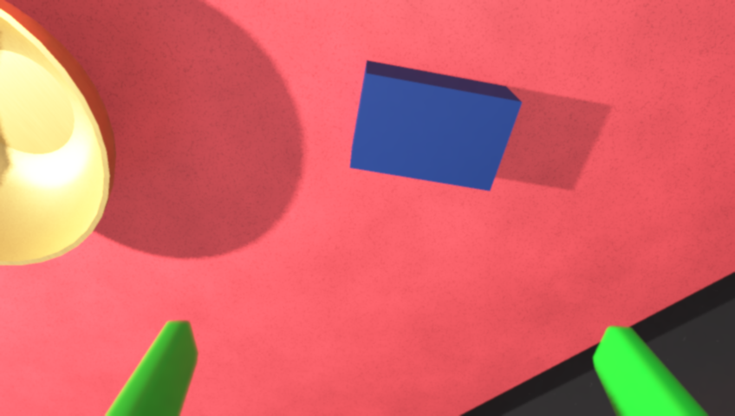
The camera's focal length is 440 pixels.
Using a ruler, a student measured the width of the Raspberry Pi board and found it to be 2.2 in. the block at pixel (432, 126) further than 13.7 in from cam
no
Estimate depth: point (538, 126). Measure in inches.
10.9
